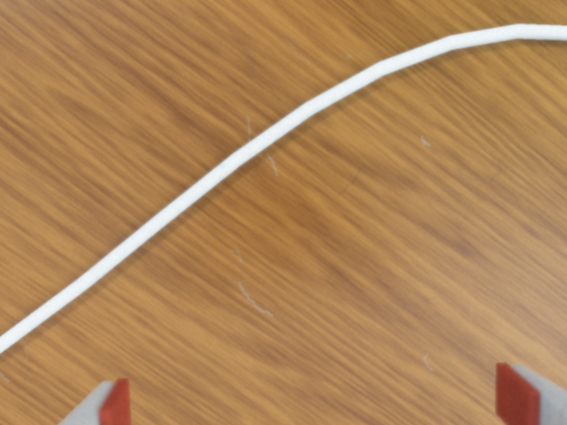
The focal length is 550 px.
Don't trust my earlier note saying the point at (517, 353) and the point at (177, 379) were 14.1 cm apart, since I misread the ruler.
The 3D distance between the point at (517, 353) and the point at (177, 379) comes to 10.5 cm.
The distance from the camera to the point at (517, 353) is 17.3 cm.
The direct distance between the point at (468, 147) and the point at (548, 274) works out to 4.6 cm.
